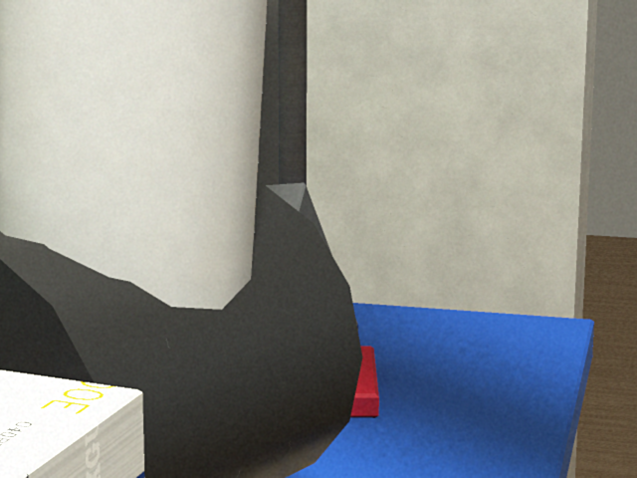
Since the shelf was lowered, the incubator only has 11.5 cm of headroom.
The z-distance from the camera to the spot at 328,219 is 198.2 cm.
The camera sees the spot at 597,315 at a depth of 422.6 cm.
